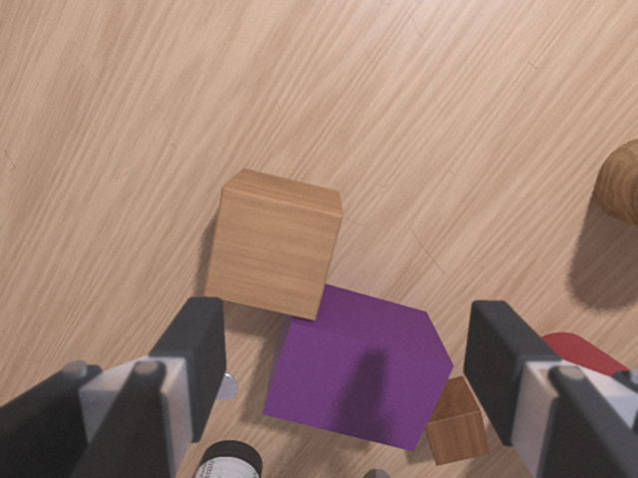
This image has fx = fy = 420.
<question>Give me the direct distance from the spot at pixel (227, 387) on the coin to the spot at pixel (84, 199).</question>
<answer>About 150 mm</answer>
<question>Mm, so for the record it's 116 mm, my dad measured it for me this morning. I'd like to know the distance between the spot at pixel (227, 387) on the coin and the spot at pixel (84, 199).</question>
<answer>116 mm</answer>
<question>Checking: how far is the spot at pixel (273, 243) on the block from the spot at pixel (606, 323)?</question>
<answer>About 174 mm</answer>
